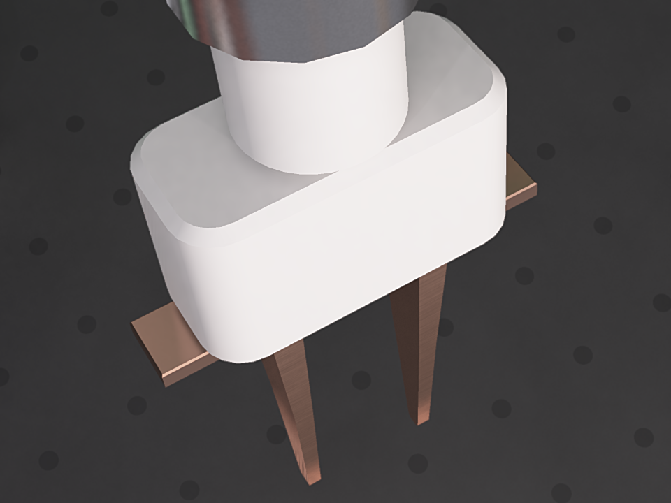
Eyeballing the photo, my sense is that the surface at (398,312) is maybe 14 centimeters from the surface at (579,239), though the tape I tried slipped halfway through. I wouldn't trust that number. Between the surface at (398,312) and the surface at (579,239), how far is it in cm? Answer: 26.5 cm
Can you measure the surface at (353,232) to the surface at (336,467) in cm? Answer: 31.4 cm
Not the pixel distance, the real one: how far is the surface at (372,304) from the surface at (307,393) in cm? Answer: 25.5 cm
